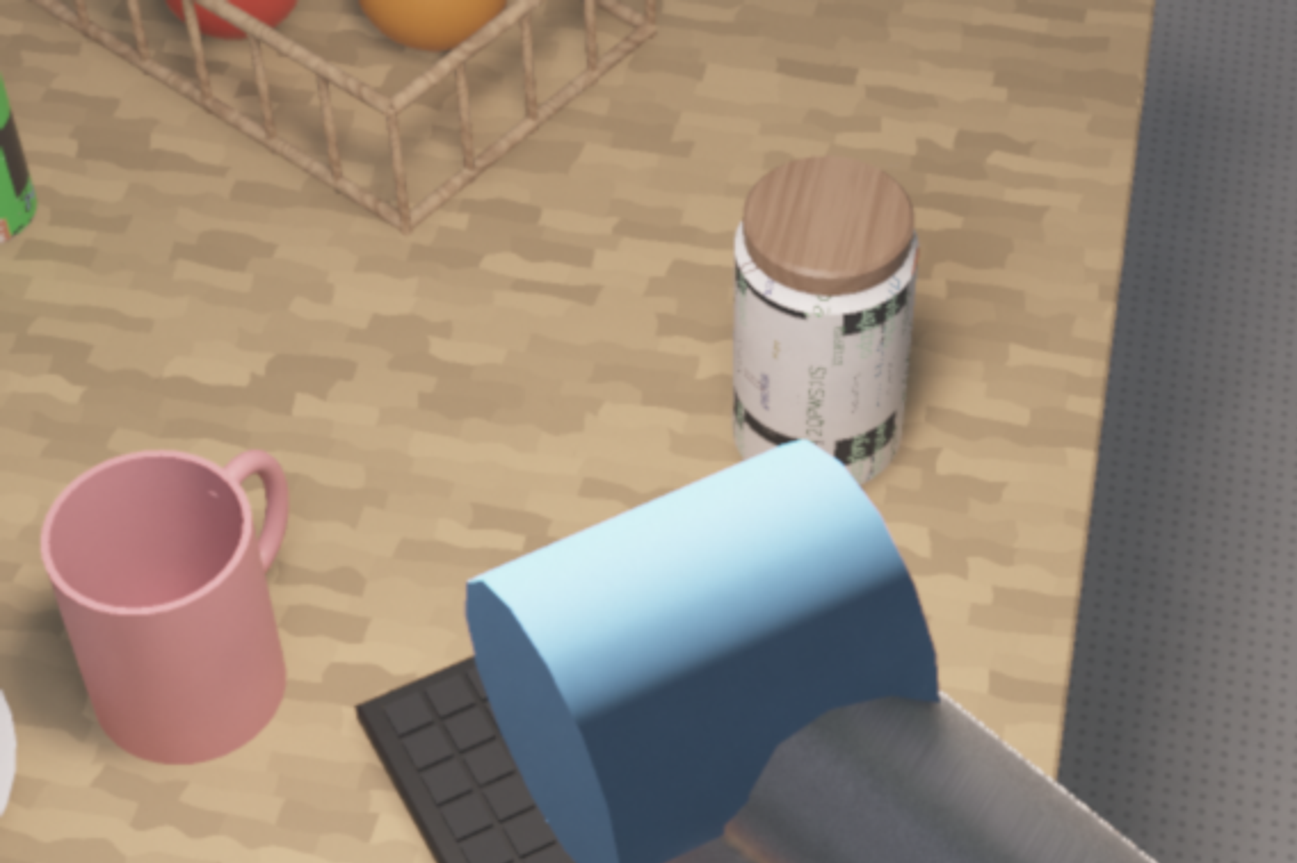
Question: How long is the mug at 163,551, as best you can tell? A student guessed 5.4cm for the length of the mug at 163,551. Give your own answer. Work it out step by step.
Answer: Depth ≈ 103.8 cm
Edges: (165, 450), (165, 763)
Apparent size = 763 − 450 = 313 px
Focal length ≈ 2530 px
True size = depth × apparent size ÷ focal length = 103.8 × 313 ÷ 2530 = 12.8 cm
